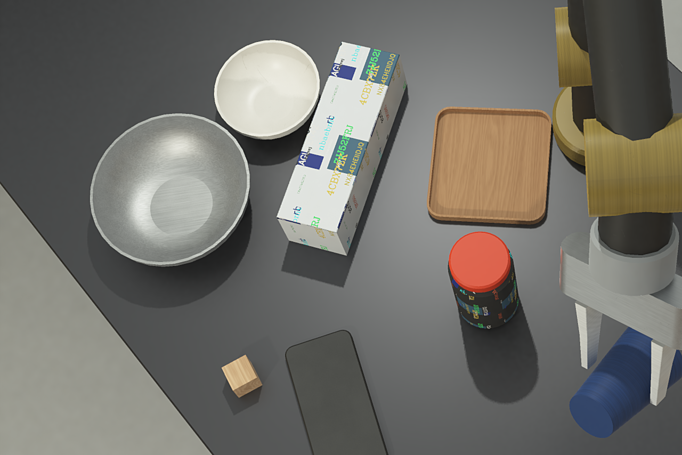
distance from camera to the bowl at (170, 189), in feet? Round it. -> 6
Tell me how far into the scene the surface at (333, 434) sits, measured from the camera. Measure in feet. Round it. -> 5
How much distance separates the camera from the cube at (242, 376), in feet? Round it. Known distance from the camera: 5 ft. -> 5
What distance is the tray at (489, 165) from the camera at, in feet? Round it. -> 5
